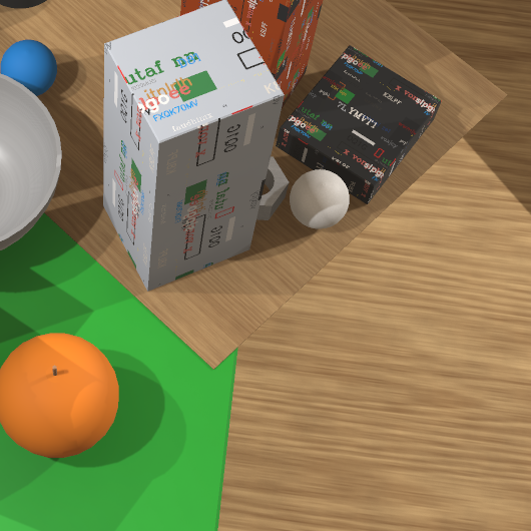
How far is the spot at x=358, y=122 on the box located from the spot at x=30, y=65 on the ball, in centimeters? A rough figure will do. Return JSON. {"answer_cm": 23}
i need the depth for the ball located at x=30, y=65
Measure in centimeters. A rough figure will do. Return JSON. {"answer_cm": 90}
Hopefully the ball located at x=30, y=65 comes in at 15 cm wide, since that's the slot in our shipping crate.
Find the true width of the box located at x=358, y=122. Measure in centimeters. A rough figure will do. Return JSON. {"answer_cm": 8}
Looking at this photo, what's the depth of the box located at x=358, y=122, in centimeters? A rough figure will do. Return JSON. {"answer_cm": 90}
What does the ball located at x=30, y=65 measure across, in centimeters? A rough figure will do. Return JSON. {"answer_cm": 4}
